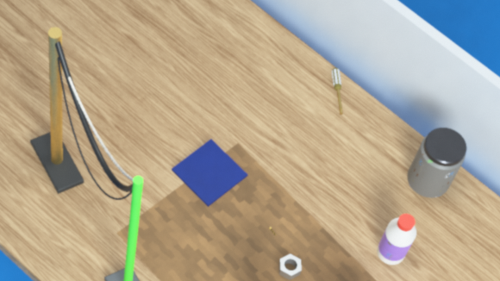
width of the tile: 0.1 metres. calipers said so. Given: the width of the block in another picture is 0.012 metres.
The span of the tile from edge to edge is 0.1 metres.
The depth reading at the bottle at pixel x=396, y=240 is 2.3 metres.
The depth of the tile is 2.4 metres.
